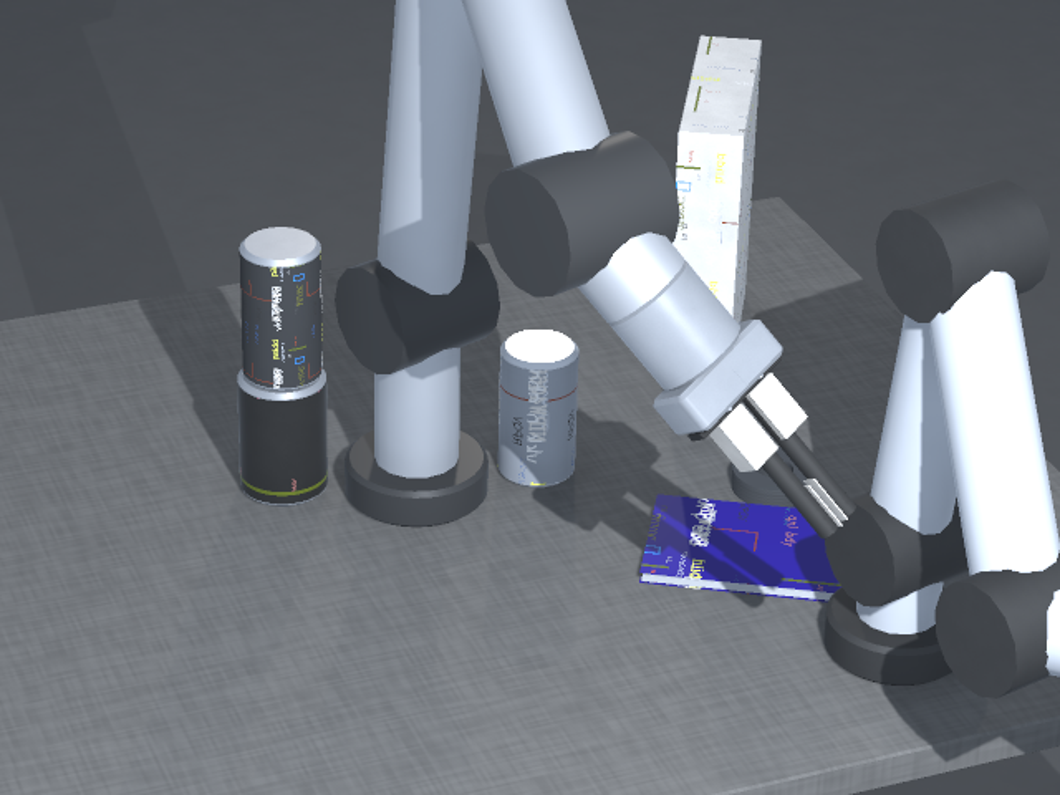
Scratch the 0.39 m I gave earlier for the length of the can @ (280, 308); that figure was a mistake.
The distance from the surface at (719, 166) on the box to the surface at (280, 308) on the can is 0.41 m.
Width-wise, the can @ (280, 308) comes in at 0.06 m.
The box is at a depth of 2.68 m.
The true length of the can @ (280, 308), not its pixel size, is 0.13 m.
